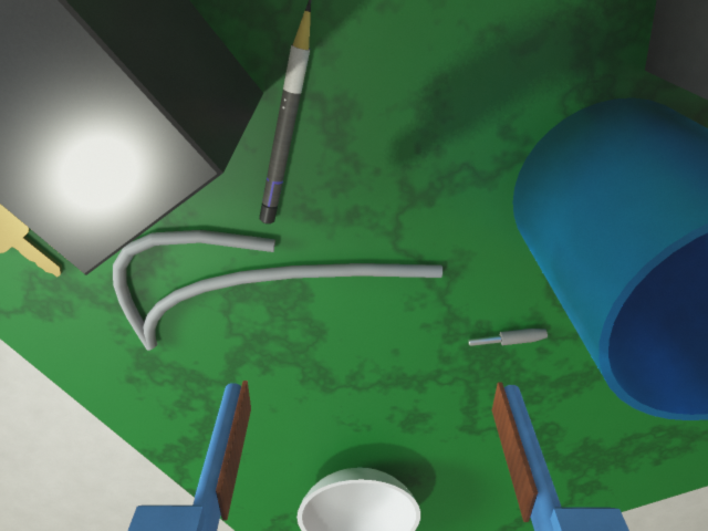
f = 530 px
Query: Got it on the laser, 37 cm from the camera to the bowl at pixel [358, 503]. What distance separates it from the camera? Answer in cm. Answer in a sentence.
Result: The camera is 37 cm from the bowl at pixel [358, 503].
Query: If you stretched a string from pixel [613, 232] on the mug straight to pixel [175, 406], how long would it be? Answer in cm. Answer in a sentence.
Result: I get 26.4 cm.
